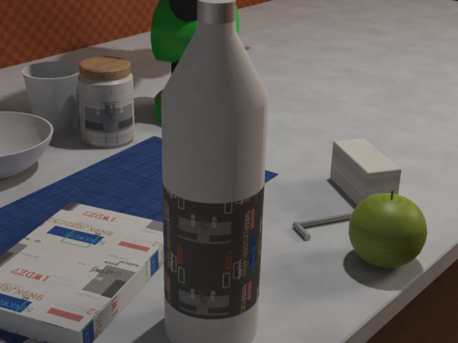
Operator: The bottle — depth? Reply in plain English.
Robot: I'd say 599mm.
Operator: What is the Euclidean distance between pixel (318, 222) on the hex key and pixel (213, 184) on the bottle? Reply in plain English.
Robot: They're about 318mm apart.
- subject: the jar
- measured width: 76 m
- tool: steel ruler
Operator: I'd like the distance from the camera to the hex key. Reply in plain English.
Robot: Close to 890mm.
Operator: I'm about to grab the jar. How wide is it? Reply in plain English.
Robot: About 76mm, going by the photo. Is 76 m a typo?
